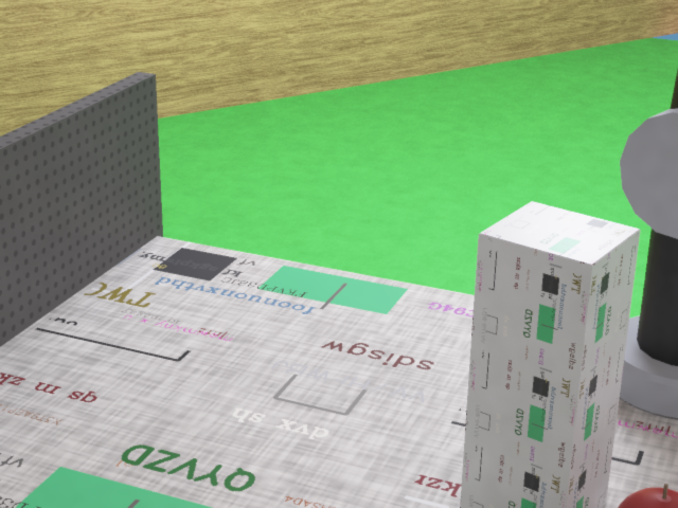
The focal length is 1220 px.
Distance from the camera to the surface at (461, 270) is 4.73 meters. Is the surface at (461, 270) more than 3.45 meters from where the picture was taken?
yep
